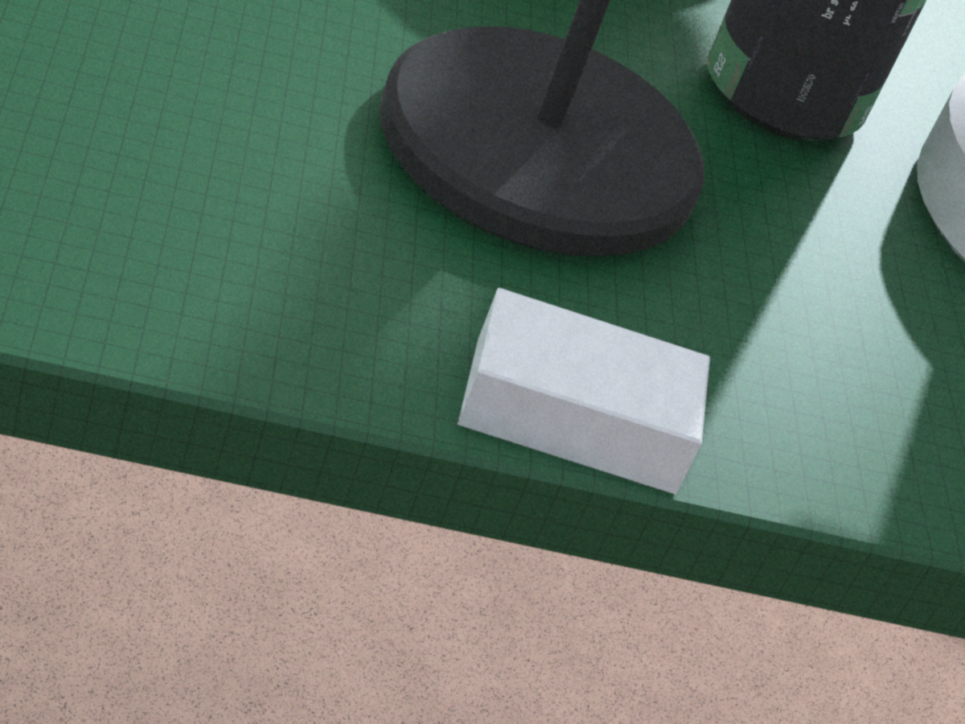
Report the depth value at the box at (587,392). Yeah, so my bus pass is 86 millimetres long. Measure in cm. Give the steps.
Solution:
Actual size ~ 6.5 cm
Edge pixels: (474, 355), (702, 427)
Size in the image = sqrt((702 - 474)**2 + (427 - 355)**2) = 239 px
Focal length ~ 1970 px
Depth = focal length * actual size / size in the image = 1970 * 6.5 / 239 = 53.6 cm
